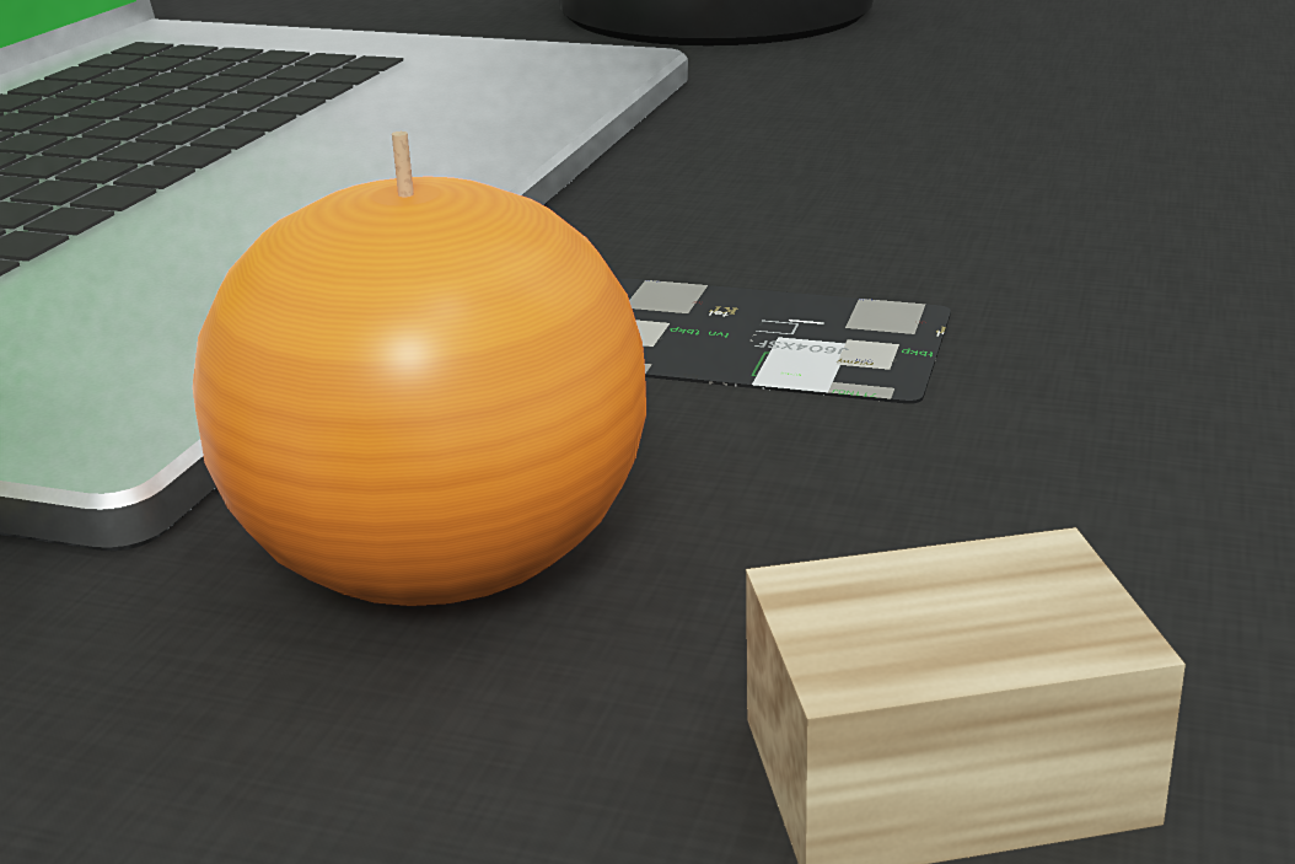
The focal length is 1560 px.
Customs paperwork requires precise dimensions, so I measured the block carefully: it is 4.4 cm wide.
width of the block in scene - 4.4 cm
